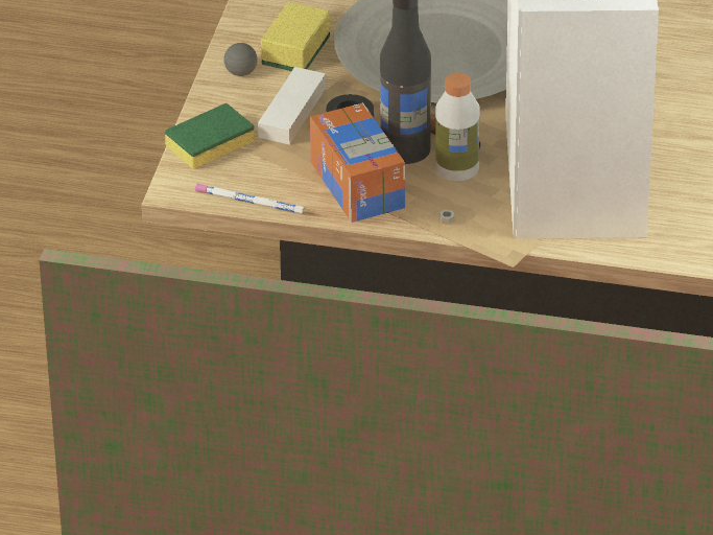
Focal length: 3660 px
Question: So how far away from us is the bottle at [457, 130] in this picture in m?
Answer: It's 4.29 m away.

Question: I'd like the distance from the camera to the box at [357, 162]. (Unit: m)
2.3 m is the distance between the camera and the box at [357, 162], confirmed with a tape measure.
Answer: It's 2.3 m away.

